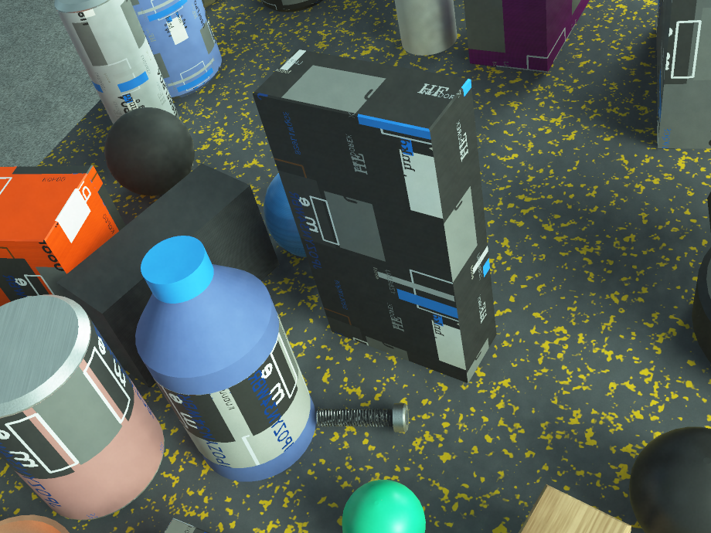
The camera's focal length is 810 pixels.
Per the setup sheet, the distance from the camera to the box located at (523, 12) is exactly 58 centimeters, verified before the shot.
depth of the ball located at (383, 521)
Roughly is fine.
35 centimeters
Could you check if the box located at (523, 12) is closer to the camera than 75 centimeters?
Yes
